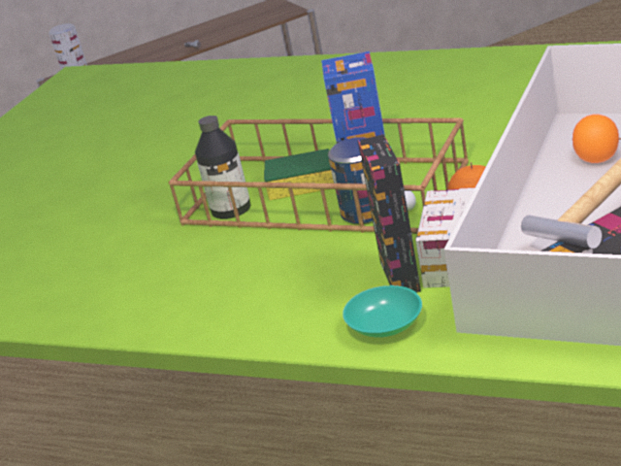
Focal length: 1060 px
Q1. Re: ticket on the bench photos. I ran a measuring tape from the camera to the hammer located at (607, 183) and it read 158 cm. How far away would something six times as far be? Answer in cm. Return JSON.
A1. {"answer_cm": 948}

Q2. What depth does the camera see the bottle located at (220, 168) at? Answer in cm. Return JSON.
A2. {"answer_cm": 185}

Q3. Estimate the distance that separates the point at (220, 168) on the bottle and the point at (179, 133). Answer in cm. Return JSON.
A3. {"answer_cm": 45}

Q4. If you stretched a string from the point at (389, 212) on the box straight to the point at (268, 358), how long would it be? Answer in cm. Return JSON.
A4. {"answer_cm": 27}

